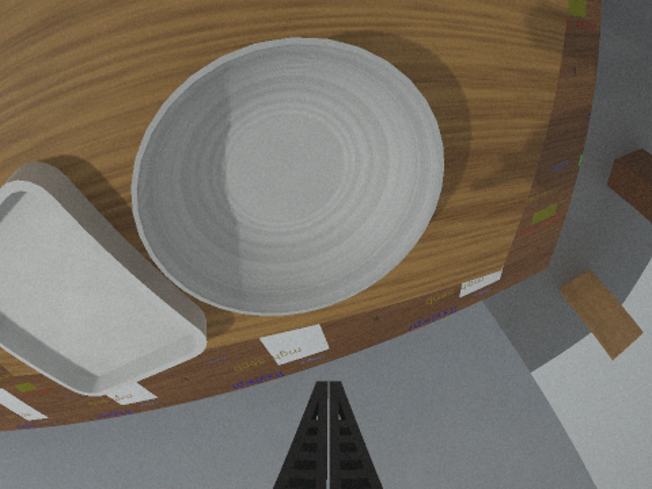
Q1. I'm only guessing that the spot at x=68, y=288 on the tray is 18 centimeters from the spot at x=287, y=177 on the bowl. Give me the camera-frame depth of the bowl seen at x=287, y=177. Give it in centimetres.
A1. 21.1 centimeters, roughly.

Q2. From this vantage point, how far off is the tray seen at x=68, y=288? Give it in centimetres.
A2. I'd say 21.4 centimeters.

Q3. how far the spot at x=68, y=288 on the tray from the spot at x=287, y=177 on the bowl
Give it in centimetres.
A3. Looks like 19.9 centimeters.

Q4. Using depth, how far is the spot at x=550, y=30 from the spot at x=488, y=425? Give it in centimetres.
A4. The distance is about 58.5 centimeters.

